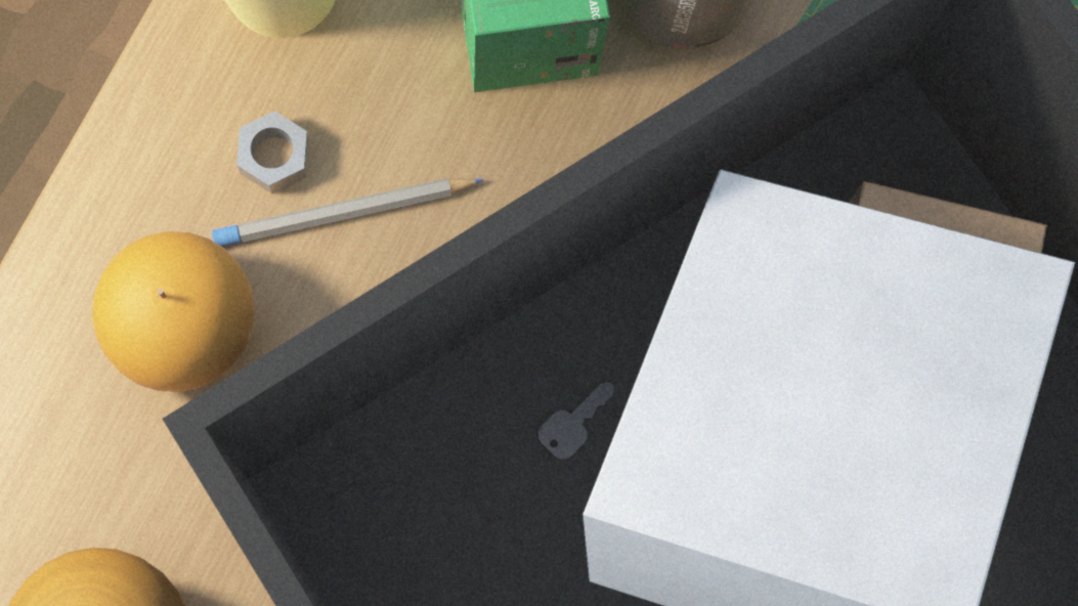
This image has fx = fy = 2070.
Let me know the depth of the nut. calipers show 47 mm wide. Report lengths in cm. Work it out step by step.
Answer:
Actual size = 4.7 cm (given)
Edge pixels: (239, 168), (307, 136)
Size in the image = √((307 - 239)² + (168 - 136)²) = 75 px
Distance = focal length × actual size / size in the image = 2070 × 4.7 / 75 = 129.7 cm
